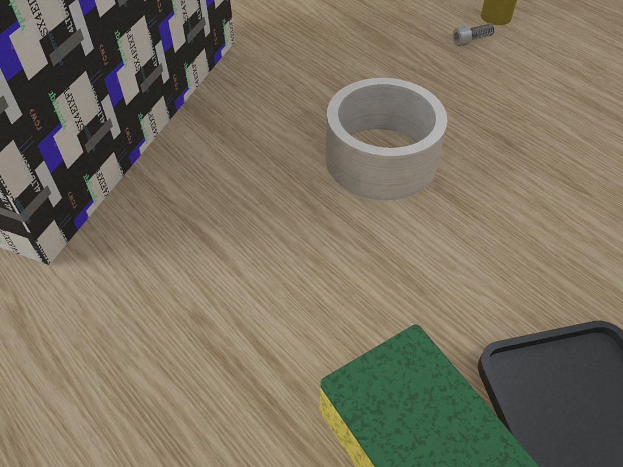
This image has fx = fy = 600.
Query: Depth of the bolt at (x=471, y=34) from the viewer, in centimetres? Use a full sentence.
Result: The distance between the lens and the bolt at (x=471, y=34) is 59 centimeters.
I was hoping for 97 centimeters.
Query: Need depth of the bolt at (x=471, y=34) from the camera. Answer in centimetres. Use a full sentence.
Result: The depth of the bolt at (x=471, y=34) is 59 centimeters.
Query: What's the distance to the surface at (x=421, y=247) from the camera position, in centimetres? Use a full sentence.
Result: Along the camera's viewing axis, the surface at (x=421, y=247) is 44 centimeters out.
